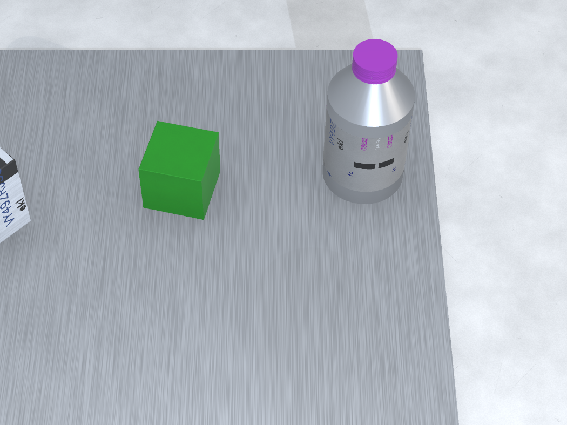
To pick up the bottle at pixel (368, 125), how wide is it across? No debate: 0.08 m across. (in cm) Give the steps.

Real size = 8.0 cm (your figure)
No estimate is needed, so the answer is 8.0 cm.
